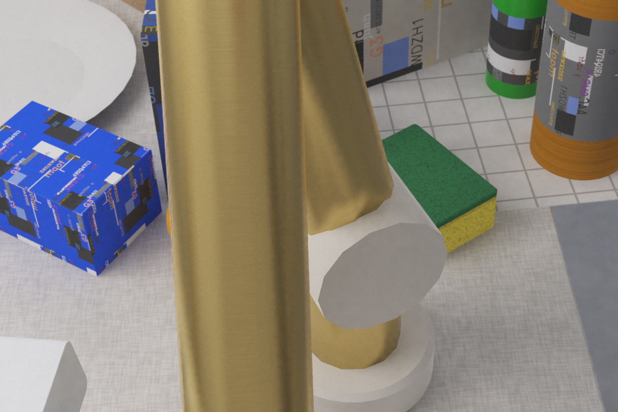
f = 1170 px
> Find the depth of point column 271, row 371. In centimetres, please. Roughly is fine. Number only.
53
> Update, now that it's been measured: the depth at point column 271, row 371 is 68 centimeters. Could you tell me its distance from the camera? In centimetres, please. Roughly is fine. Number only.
68
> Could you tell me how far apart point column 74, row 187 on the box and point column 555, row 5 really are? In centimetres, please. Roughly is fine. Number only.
47
